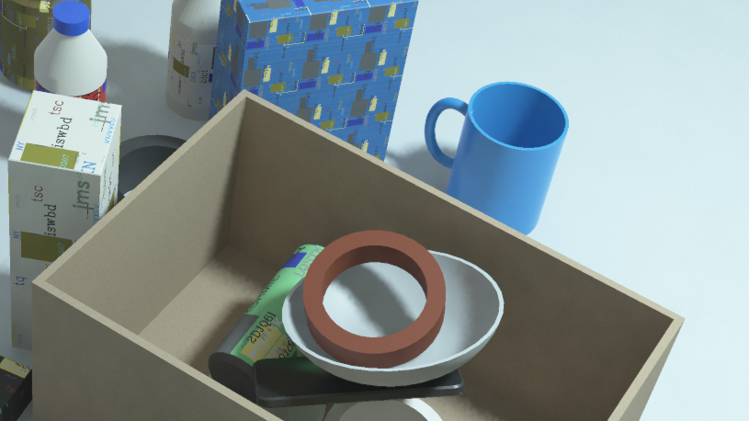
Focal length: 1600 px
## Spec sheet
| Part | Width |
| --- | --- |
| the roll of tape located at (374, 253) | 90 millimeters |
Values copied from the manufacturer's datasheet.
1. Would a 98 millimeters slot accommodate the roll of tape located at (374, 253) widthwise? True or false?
true
